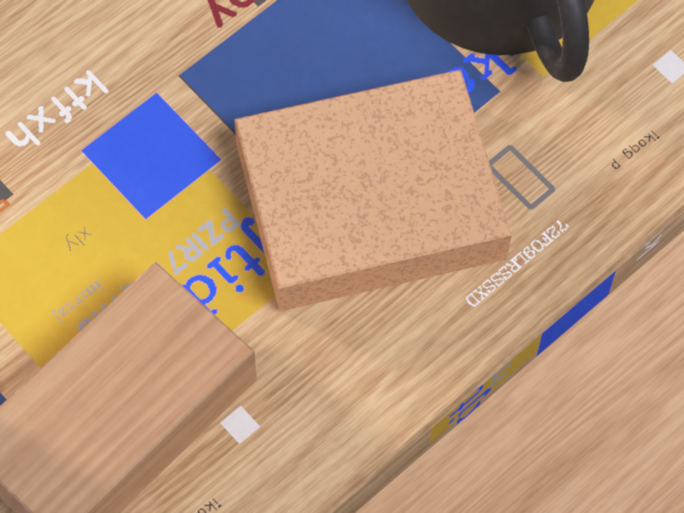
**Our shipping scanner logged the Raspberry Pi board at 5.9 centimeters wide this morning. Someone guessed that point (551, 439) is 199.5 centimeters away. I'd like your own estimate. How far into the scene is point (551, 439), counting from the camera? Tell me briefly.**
Estimated at 178.1 centimeters.

